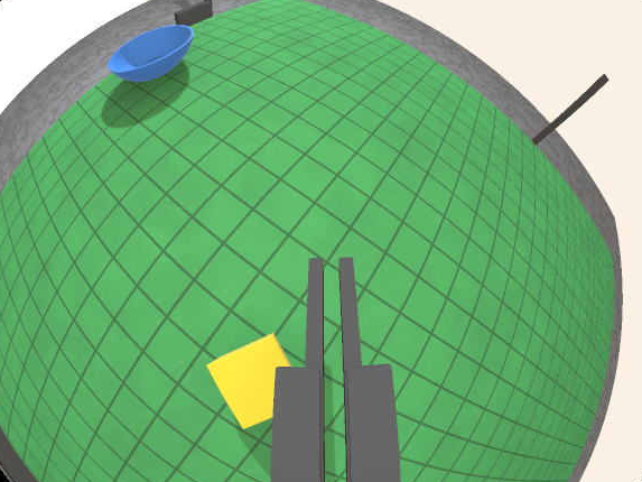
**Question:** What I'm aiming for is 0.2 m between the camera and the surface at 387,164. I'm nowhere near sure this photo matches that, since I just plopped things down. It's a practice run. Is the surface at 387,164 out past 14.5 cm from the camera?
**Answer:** yes

